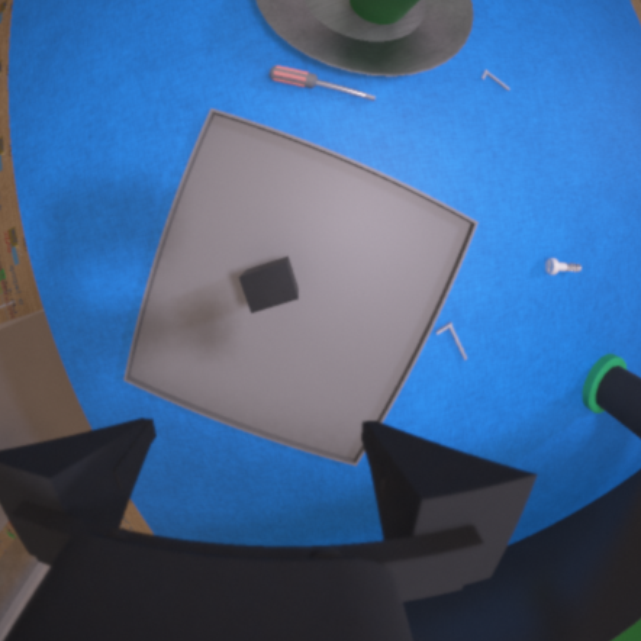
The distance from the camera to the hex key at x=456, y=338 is 0.36 m.
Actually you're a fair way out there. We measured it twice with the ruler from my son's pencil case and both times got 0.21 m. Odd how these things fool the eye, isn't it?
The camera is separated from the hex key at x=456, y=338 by 0.21 m.
